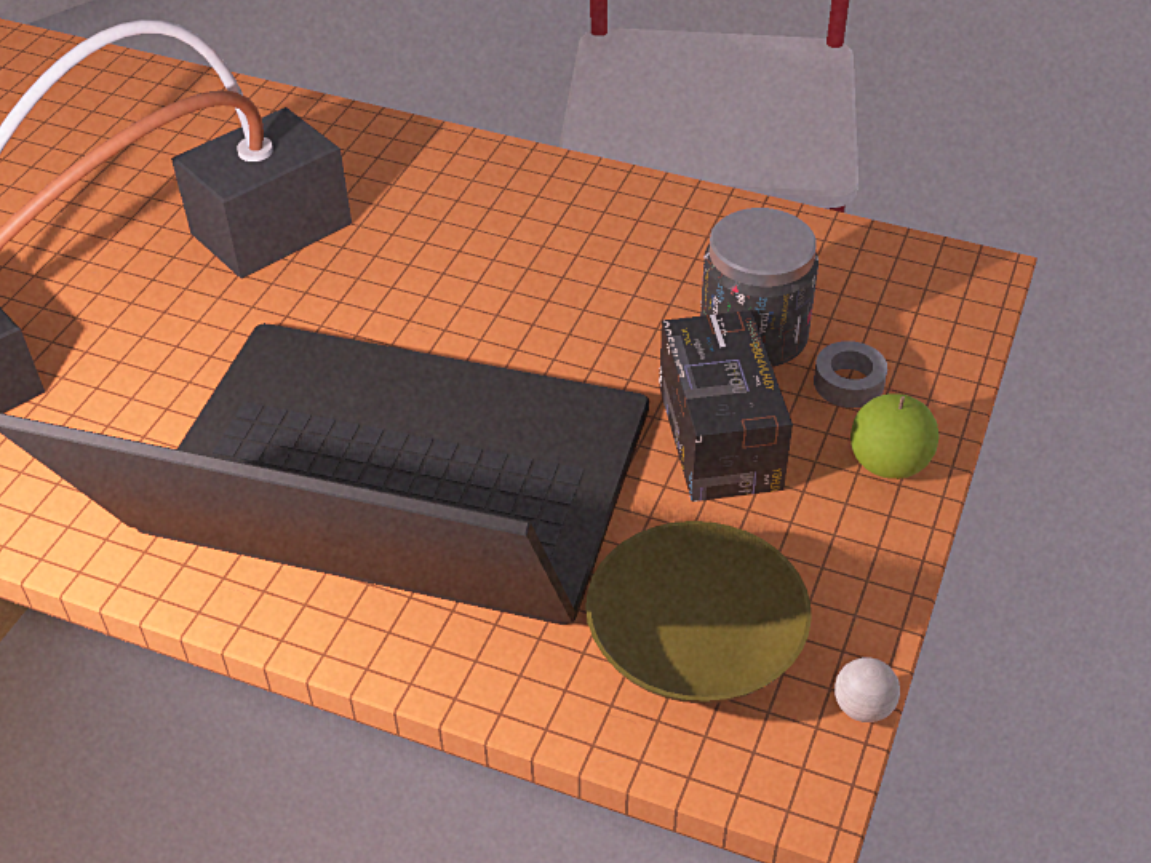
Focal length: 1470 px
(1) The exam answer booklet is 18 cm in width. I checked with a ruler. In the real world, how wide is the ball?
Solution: 3.8 cm
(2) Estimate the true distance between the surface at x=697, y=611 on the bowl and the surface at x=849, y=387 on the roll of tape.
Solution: 23.2 cm
